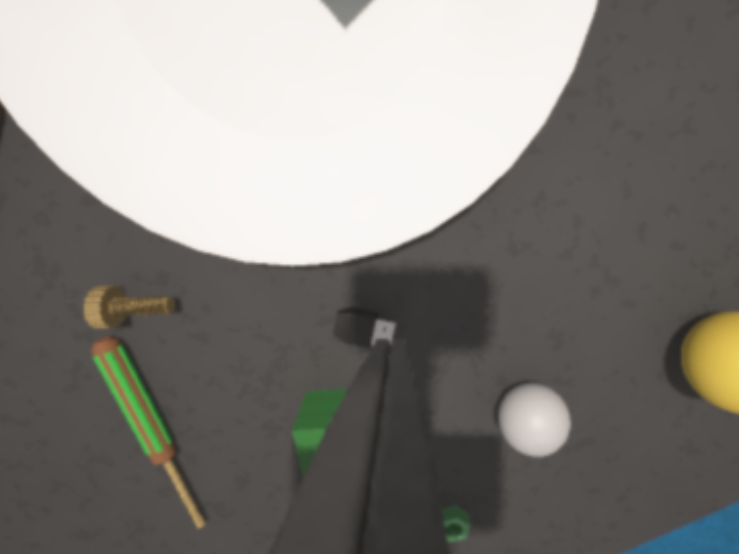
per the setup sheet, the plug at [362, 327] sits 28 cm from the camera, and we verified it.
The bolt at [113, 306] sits 28.3 cm from the camera.
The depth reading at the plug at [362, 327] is 28 cm.
